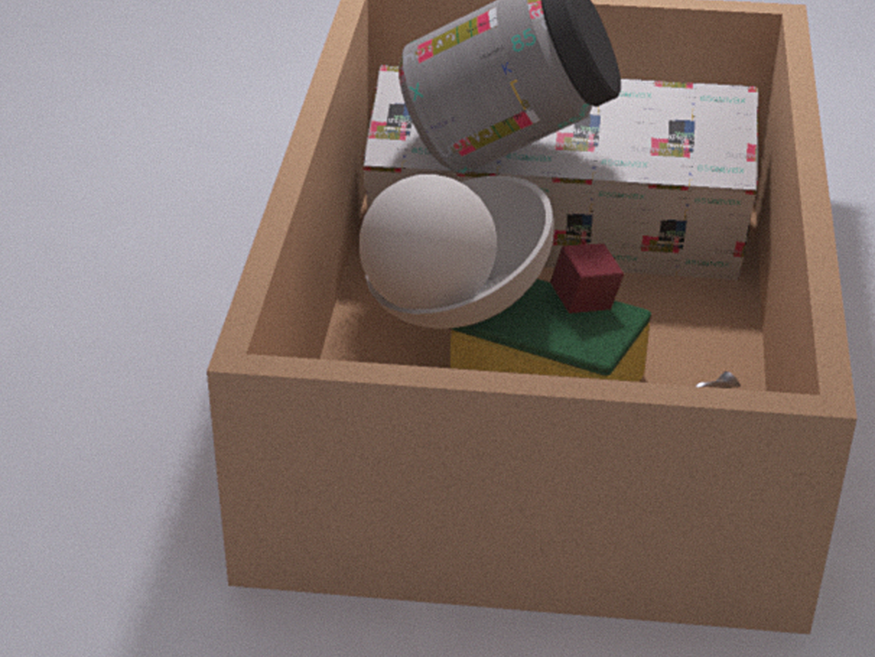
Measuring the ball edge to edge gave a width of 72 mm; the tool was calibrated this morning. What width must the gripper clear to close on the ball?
72 mm

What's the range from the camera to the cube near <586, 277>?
around 927 mm

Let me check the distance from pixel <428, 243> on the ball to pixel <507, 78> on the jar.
around 115 mm

